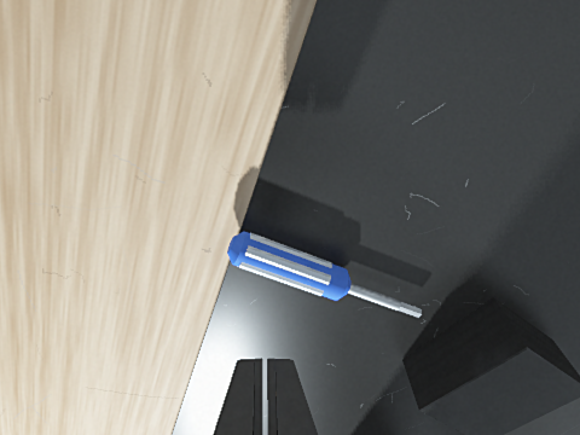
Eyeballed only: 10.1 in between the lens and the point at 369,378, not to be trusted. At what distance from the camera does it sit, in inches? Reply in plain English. Depth: 7.5 in.
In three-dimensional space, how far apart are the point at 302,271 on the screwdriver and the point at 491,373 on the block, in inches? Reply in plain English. Just about 3.2 in.
